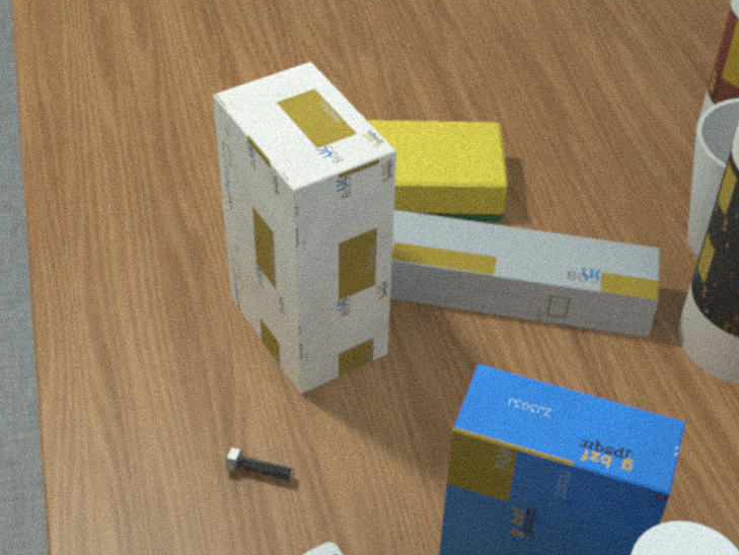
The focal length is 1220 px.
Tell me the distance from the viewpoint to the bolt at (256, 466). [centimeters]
69 centimeters.
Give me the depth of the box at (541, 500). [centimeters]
51.1 centimeters.
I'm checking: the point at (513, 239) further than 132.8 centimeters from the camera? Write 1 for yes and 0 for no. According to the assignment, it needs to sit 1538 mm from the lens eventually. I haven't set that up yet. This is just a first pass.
0.
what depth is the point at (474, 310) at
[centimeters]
78.6 centimeters.
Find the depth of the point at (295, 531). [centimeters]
67.1 centimeters.
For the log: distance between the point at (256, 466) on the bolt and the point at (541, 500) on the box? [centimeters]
22.5 centimeters.
